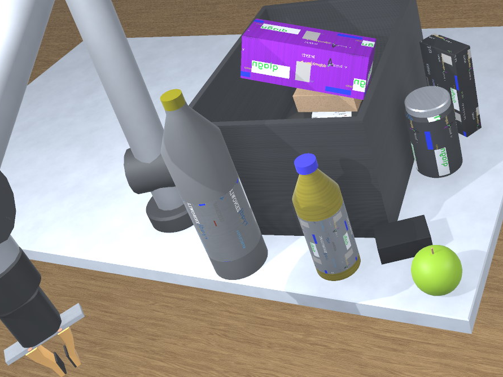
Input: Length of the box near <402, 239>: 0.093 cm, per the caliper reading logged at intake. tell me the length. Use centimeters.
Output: It looks closer to 7.8 cm, so I'd double-check that 0.093 cm.
